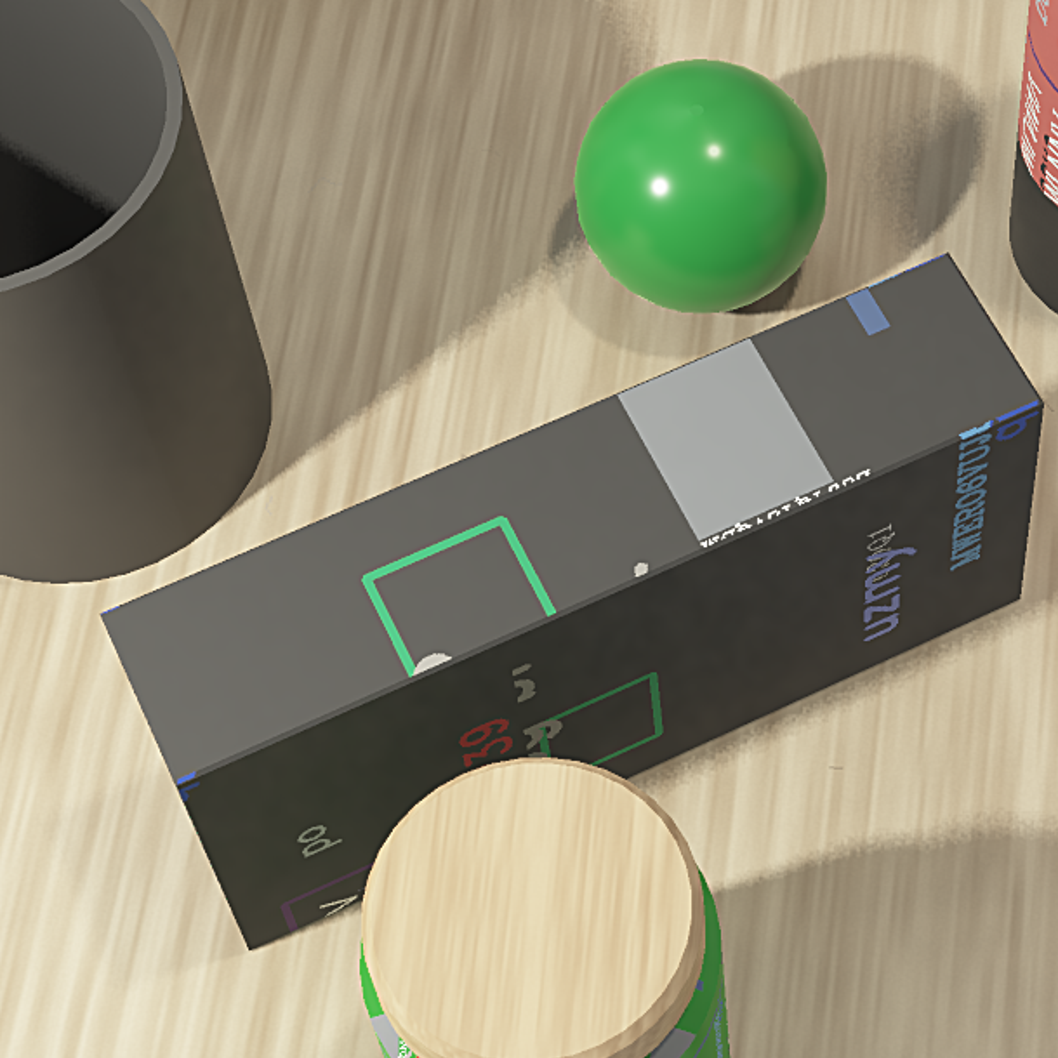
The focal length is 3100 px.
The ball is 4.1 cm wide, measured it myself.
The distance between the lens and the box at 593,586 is 43.3 cm.
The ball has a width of 4.1 cm.
